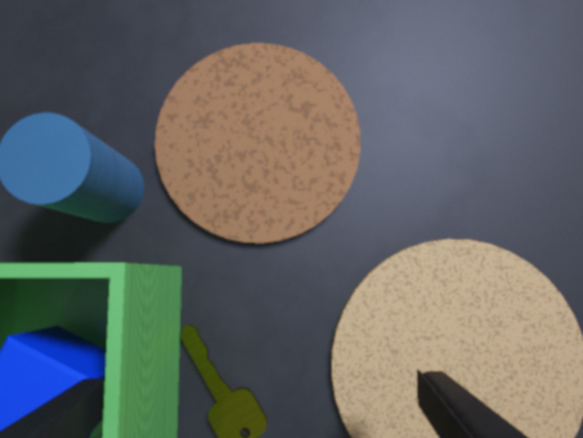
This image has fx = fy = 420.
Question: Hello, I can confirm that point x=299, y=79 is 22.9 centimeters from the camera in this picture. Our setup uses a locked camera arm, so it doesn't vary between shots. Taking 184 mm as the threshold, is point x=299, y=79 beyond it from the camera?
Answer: yes

